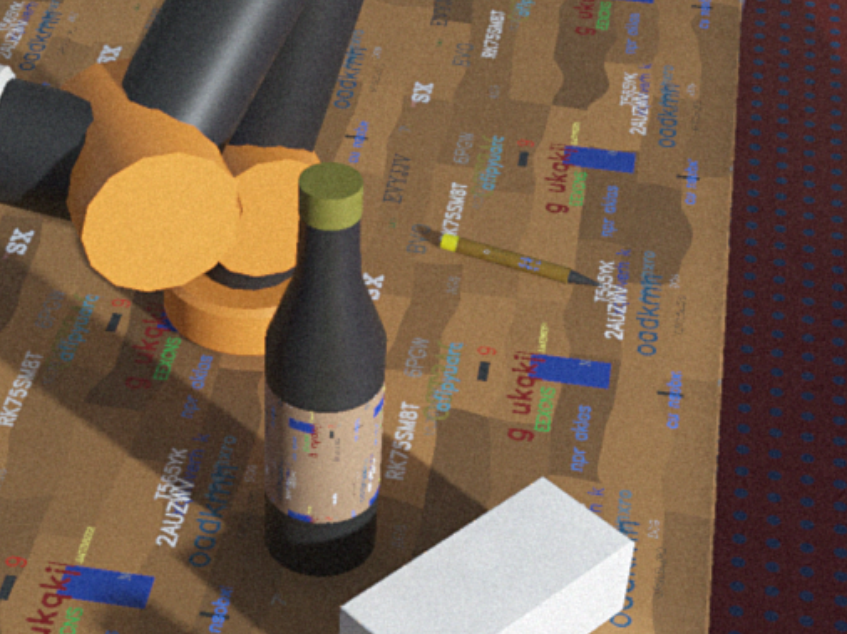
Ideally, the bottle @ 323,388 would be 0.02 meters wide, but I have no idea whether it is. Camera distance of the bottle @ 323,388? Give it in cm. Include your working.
Real size ≈ 5.8 cm
Opposite edges: (265, 369), (384, 369)
Size in the image = 384 - 265 = 119 px
Focal length ≈ 2030 px
Depth = focal length · real size / size in the image = 2030 · 5.8 / 119 = 98.9 cm
